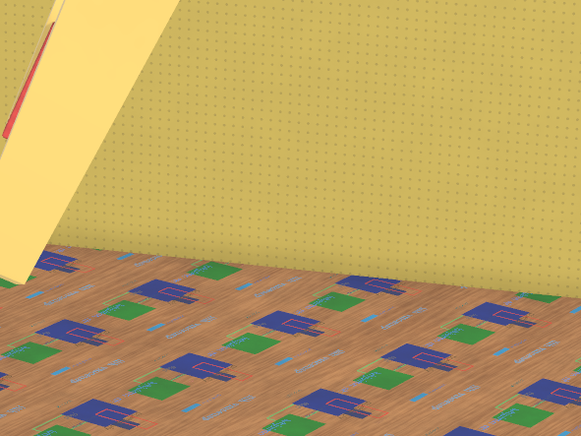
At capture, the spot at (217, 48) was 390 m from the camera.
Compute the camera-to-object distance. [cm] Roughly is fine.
390 m can't be right. It looks like about 394 cm.
